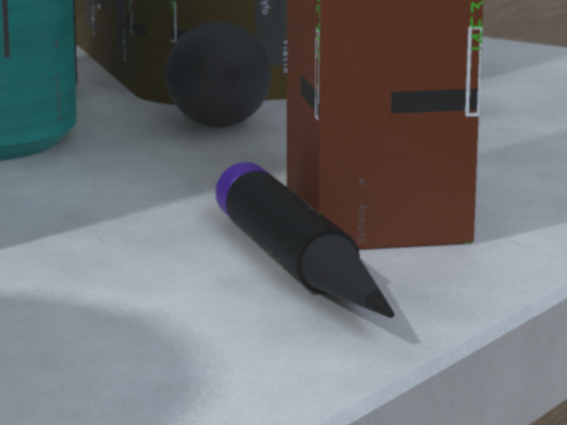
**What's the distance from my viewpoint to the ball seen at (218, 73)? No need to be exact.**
About 0.52 m.

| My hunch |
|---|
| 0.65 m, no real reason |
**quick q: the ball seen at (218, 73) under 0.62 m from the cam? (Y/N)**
Y

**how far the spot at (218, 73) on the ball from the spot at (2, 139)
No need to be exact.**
That's roughly 0.07 m.

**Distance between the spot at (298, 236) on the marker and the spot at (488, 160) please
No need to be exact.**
~0.13 m

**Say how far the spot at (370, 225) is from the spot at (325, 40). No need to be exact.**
Just about 0.05 m.

